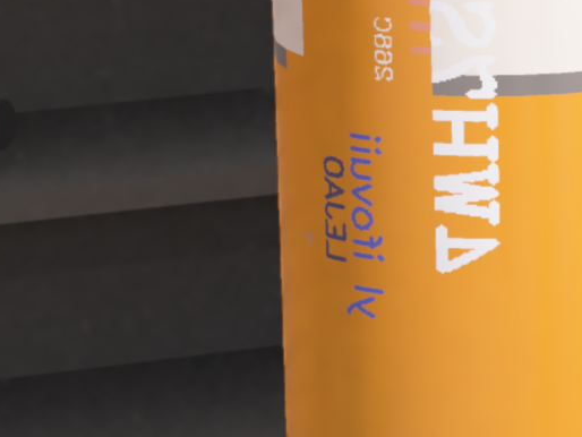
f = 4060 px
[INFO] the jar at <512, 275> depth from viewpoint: 58.7 centimeters
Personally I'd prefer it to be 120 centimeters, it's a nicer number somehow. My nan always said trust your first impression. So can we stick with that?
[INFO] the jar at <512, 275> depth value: 58.7 centimeters
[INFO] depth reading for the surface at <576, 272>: 58.8 centimeters
